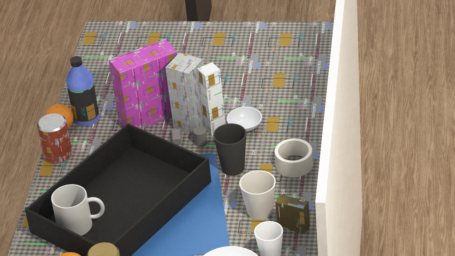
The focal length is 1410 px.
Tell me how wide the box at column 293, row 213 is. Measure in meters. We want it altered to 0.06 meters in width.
0.08
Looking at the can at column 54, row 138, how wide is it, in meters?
0.07
